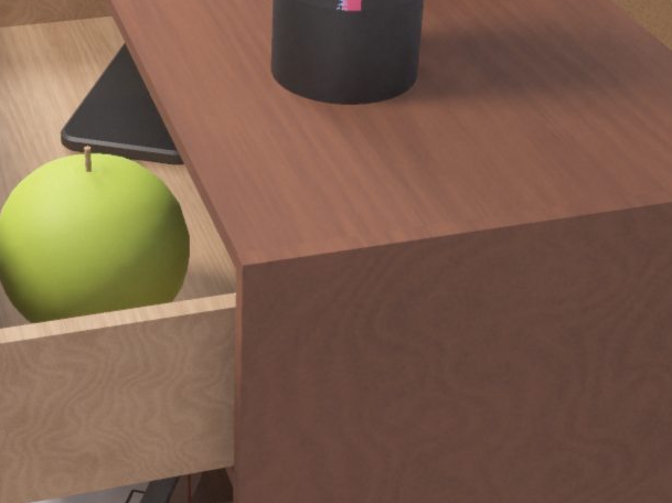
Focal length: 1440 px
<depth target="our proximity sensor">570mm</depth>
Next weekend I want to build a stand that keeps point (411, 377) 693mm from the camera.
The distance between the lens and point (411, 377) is 521mm.
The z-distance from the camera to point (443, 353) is 520mm.
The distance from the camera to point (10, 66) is 790mm.
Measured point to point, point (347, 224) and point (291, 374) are 56mm apart.
